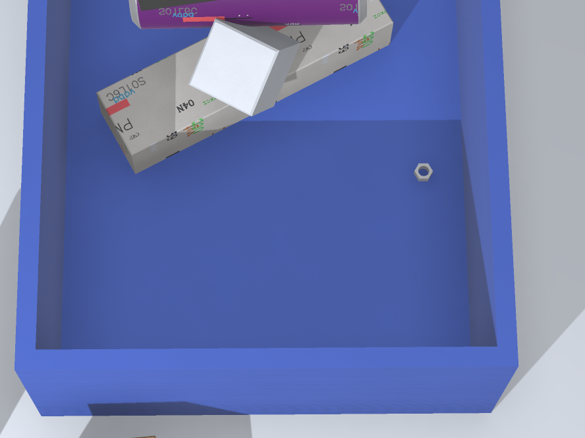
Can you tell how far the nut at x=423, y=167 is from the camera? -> 109.5 cm, roughly.
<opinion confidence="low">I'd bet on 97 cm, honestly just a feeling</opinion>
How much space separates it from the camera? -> It's roughly 109.5 cm from the lens.
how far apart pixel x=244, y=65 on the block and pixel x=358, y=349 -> approx 18.5 cm
